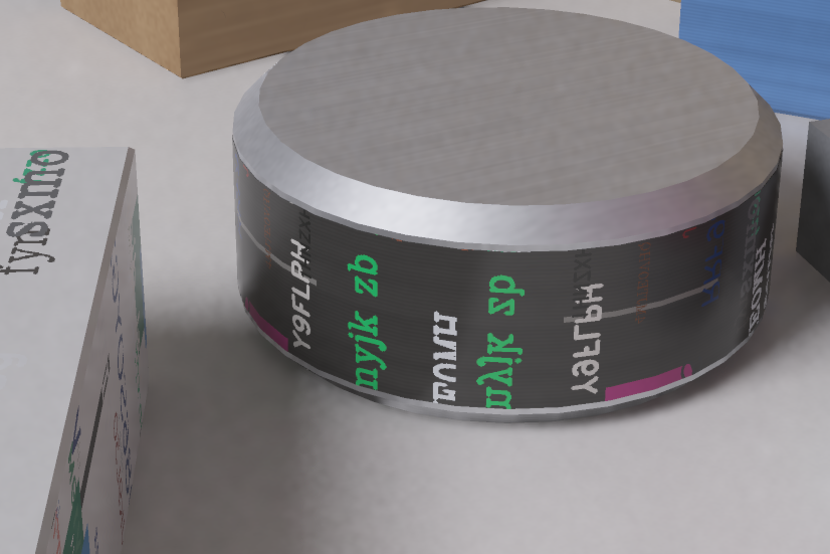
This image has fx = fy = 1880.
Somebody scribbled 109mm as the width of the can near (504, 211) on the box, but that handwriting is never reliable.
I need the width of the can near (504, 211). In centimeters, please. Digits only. 8.1
